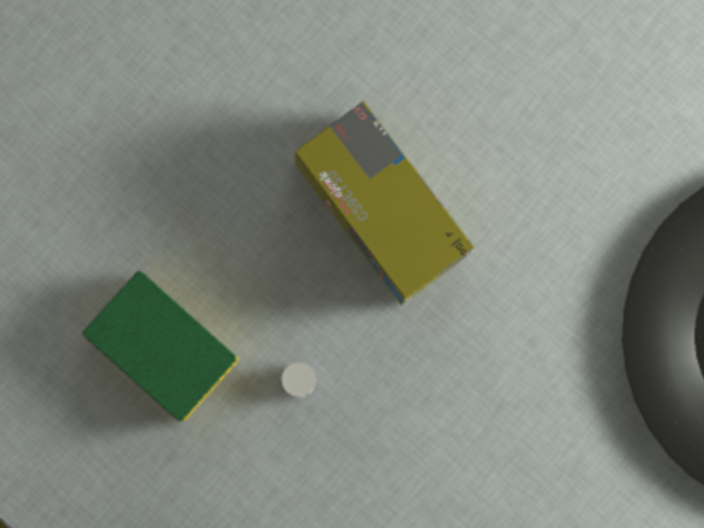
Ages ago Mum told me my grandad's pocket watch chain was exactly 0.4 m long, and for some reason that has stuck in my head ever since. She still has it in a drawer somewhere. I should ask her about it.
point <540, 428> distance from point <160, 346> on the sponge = 0.3 m
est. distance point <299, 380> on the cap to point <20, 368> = 0.2 m
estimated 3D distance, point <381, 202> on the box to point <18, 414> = 0.3 m
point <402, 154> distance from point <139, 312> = 0.2 m
